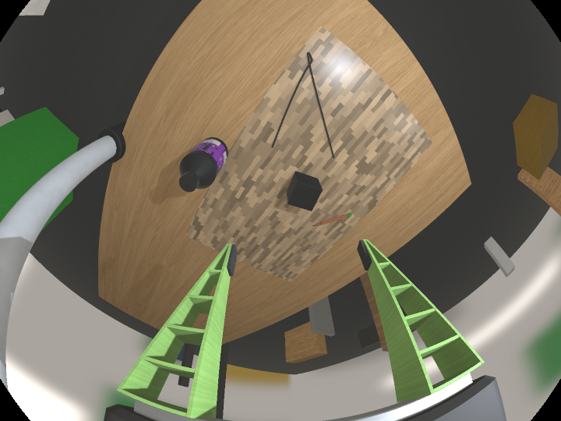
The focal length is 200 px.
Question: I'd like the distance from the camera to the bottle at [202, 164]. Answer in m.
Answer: In camera coordinates, the bottle at [202, 164] has a depth of 0.302m.

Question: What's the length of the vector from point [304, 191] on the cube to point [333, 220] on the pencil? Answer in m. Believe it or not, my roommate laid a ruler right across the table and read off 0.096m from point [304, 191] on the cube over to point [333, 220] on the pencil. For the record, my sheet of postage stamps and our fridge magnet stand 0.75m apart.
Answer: As the crow flies, point [304, 191] on the cube to point [333, 220] on the pencil is 0.096m.

